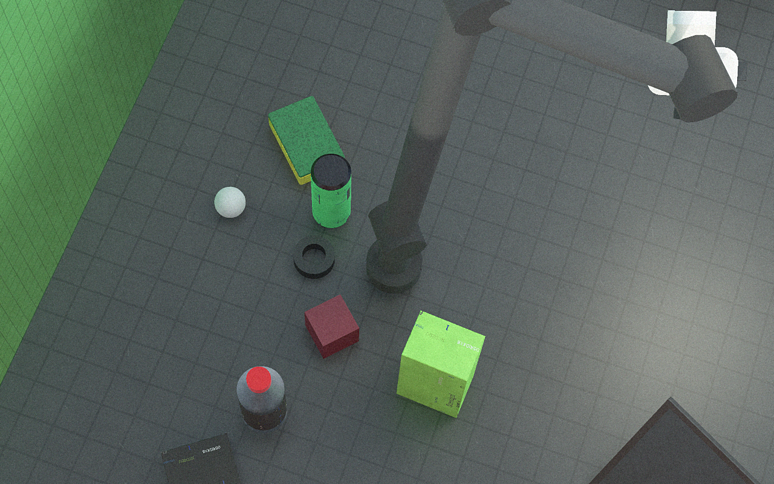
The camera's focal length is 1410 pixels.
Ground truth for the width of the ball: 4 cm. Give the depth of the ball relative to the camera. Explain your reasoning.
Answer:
Real size ≈ 4.0 cm, as given
Edges: (214, 202), (245, 202)
Apparent size = 245 − 214 = 31 px
Distance = focal length × real size / apparent size = 1410 × 4.0 / 31 = 181.9 cm
